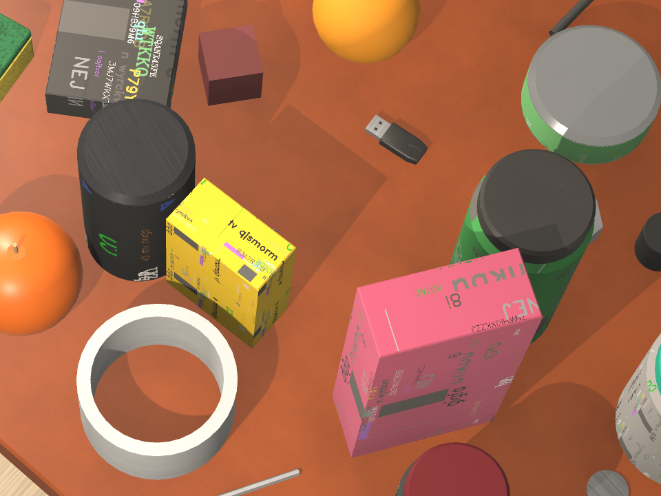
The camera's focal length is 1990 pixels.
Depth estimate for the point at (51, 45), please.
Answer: 126.6cm
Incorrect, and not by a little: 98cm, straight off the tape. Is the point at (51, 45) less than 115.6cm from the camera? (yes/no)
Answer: Yes
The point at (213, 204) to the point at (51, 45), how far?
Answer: 16cm
